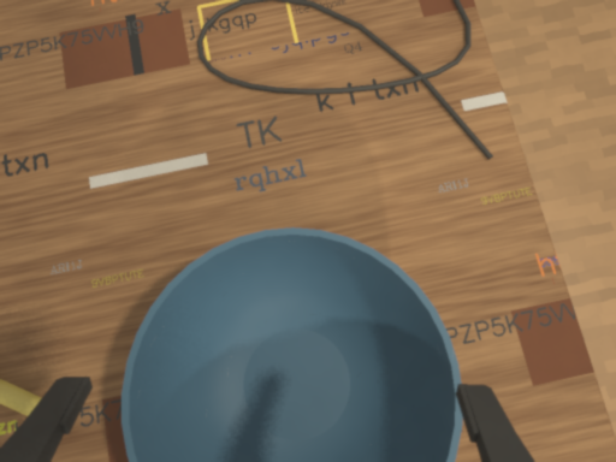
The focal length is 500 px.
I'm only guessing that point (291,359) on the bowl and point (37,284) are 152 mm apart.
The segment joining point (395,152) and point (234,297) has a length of 121 mm.
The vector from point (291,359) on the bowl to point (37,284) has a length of 143 mm.
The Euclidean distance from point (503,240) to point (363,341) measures 94 mm.
